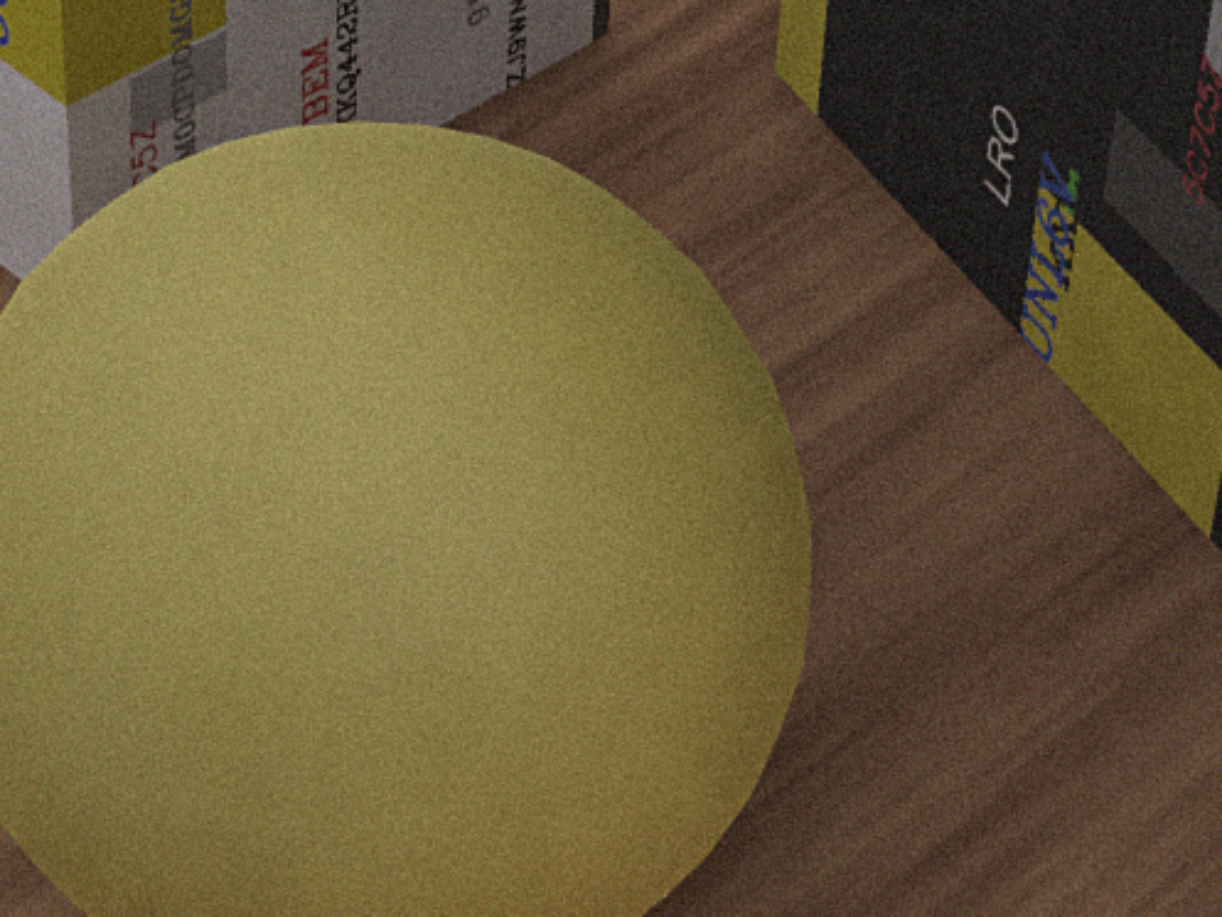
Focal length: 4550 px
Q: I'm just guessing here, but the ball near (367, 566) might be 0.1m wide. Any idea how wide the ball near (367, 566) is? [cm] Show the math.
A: Distance: about 33.1 cm
Edges: (52, 251), (680, 879)
Size in pixels = sqrt((680 - 52)^2 + (879 - 251)^2) = 888 px
True size = distance * size in pixels / focal length = 33.1 * 888 / 4550 = 6.5 cm
